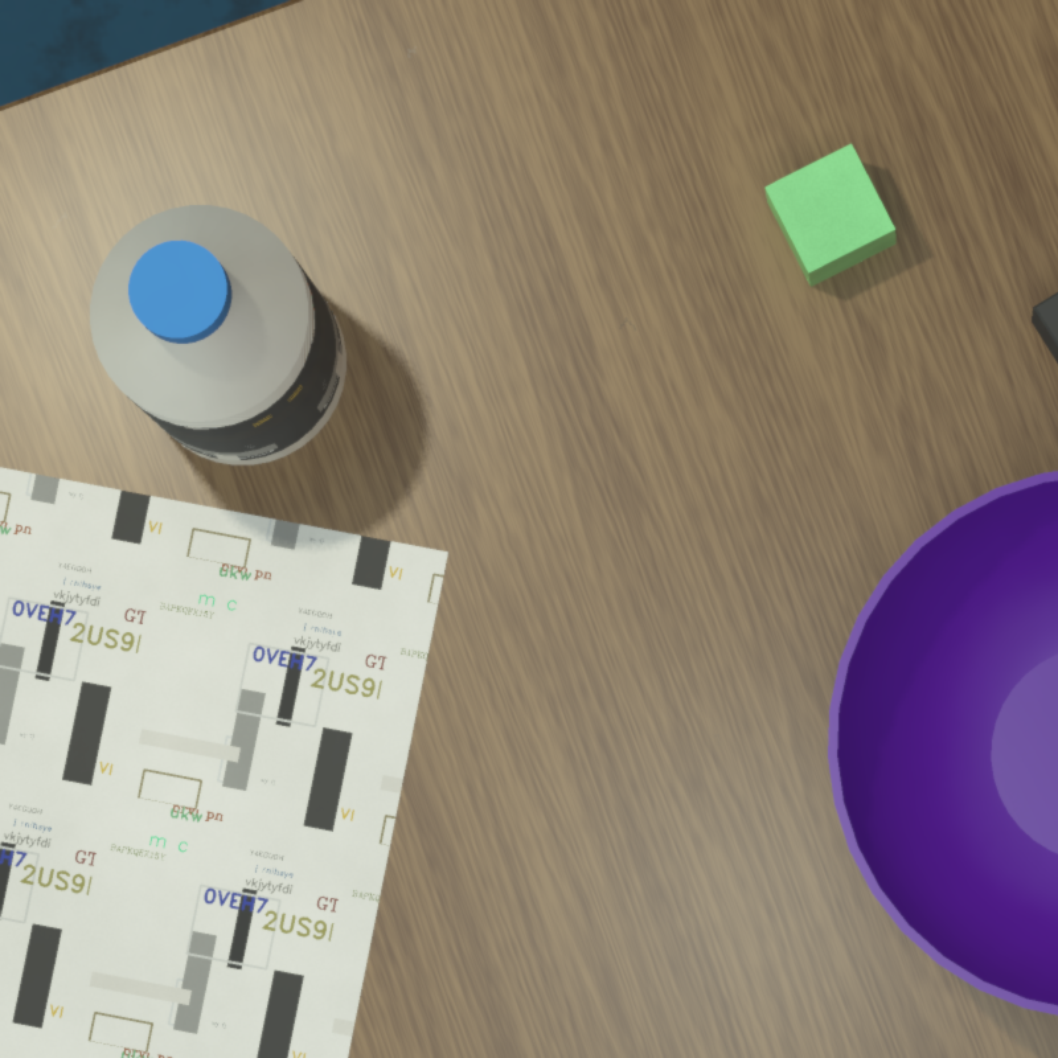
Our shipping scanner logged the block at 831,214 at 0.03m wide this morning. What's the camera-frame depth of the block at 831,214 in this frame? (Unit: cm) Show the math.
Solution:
Physical size = 3.0 cm (as stated)
Edges: (786, 237), (876, 192)
Apparent size = sqrt((876 - 786)^2 + (237 - 192)^2) = 101 px
Focal length: about 5880 px
Distance from the camera = focal length * physical size / apparent size = 5880 * 3.0 / 101 = 174.7 cm
